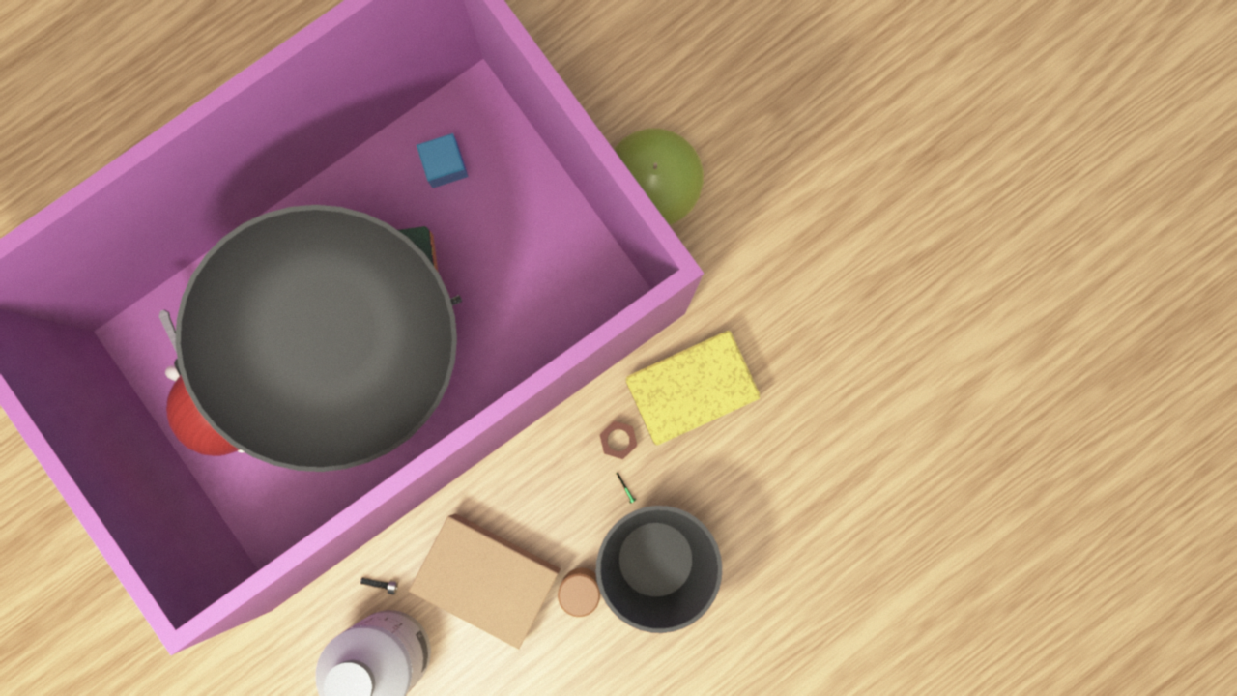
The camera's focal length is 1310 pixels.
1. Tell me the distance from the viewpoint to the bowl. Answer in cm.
~86.2 centimeters
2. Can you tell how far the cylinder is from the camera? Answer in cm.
~92.1 centimeters
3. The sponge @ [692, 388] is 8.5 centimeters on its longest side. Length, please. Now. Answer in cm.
8.5 centimeters
